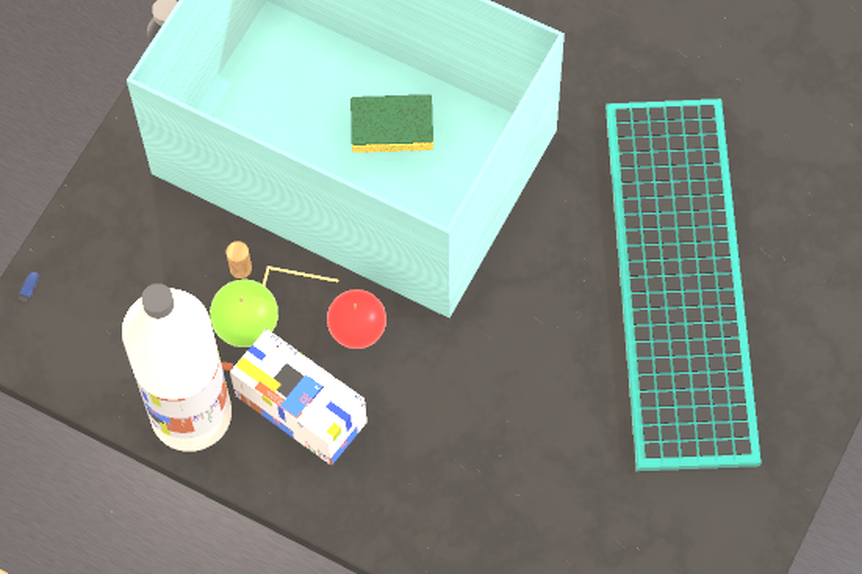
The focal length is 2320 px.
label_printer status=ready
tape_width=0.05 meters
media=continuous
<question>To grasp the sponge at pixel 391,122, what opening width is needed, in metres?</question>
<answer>Close to 0.06 meters.</answer>
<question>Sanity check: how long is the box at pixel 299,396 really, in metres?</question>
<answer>0.15 meters or so.</answer>
